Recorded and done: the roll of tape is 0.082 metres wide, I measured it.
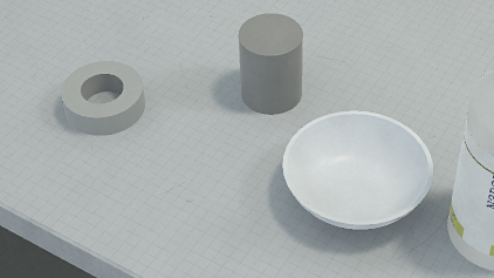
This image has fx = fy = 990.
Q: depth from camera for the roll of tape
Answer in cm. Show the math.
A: True span ≈ 8.2 cm (given)
Endpoints: (63, 106), (143, 90)
Span in the image = √((143 − 63)² + (106 − 90)²) = 82 px
Distance = focal length × true span ÷ span in the image = 990 × 8.2 ÷ 82 = 99.0 cm
